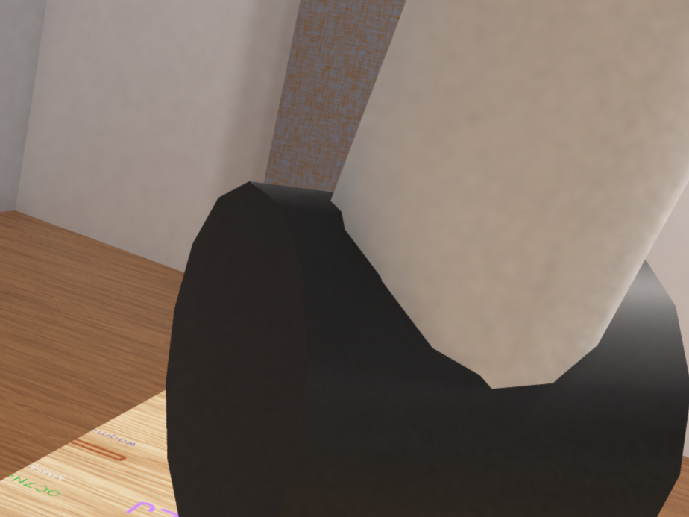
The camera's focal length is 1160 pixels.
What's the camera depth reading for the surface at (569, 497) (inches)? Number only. 11.3
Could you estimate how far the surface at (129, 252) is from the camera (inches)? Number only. 168.1
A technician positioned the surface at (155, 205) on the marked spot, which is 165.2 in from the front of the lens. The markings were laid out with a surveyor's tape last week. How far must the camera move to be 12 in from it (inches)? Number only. 153.2
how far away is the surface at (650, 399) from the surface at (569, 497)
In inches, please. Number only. 1.3
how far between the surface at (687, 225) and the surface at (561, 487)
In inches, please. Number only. 125.6
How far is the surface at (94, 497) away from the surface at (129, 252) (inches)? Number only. 145.9
